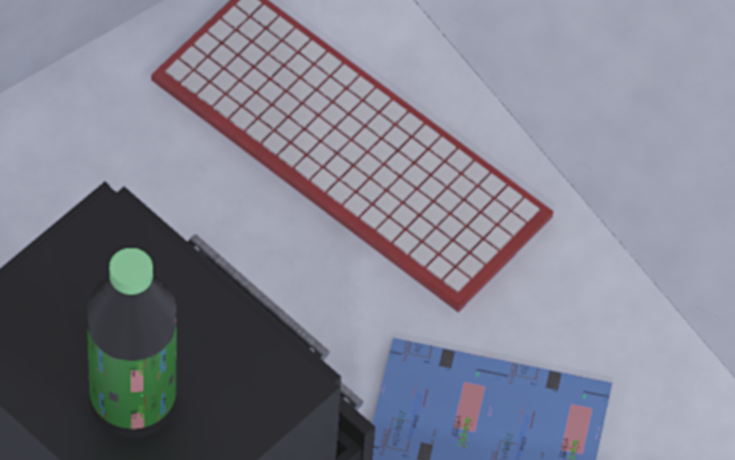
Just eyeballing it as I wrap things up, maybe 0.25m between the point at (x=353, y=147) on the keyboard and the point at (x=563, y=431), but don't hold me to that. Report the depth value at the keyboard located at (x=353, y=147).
About 3.92m from the camera.
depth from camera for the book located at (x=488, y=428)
Somewhere near 3.79m.
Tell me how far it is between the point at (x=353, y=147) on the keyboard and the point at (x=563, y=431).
About 0.33m, straight-line.
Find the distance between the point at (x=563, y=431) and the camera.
Maybe 3.79m.
